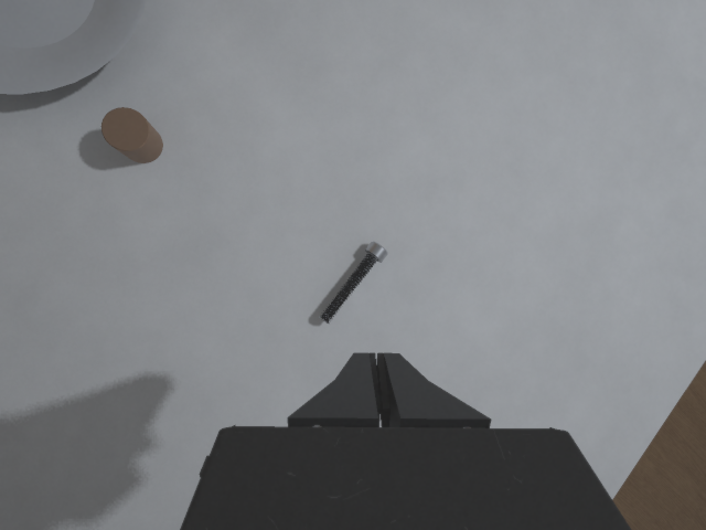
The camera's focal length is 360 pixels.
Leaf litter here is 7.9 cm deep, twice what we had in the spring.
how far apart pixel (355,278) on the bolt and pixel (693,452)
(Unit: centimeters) 184.2 cm
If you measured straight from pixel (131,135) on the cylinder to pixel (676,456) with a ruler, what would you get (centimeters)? 193.4 cm
